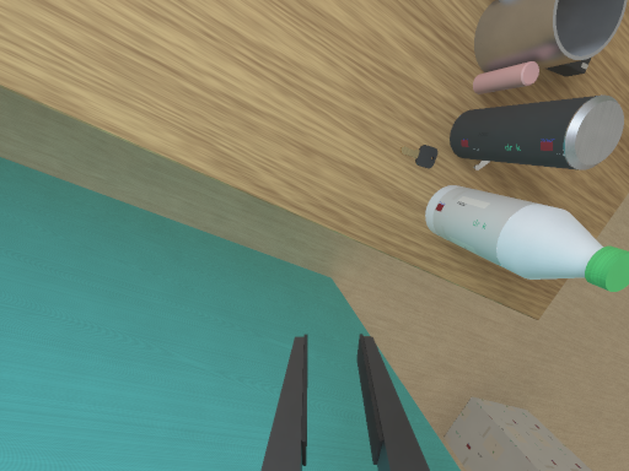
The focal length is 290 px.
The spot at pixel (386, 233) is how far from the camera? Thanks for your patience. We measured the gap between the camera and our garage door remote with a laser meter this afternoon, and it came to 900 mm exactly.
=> approx. 351 mm
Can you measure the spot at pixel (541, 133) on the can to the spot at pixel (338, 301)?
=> approx. 823 mm
